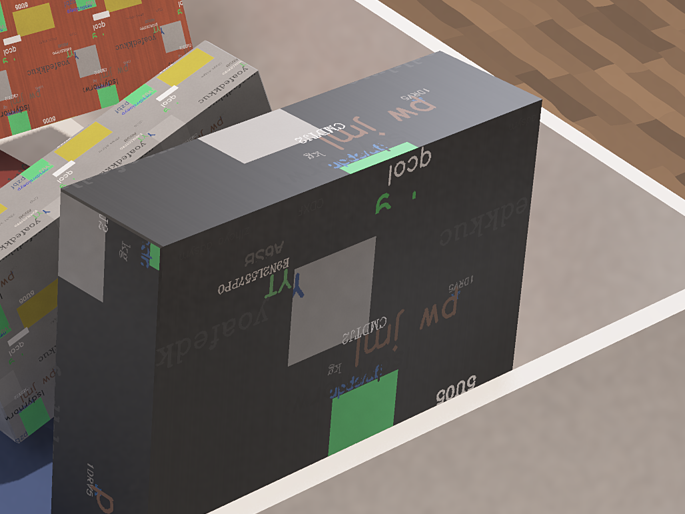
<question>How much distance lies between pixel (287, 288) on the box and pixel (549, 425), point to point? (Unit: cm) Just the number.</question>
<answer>13</answer>
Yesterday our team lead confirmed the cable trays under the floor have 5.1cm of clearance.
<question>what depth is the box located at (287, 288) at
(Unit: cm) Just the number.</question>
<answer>121.1</answer>
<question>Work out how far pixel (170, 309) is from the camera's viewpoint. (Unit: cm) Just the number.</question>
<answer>116.6</answer>
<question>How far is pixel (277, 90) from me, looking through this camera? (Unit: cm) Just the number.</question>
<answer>152.6</answer>
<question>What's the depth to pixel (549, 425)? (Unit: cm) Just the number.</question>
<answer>126.2</answer>
